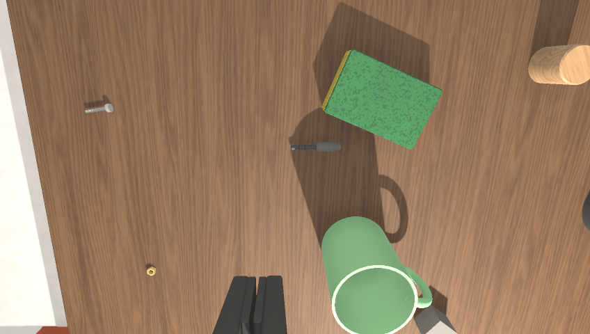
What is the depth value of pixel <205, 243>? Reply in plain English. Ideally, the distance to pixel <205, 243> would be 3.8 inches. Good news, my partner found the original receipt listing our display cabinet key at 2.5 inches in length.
Estimated at 17.1 inches.

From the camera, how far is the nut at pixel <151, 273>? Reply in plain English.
Its depth is about 17.5 inches.

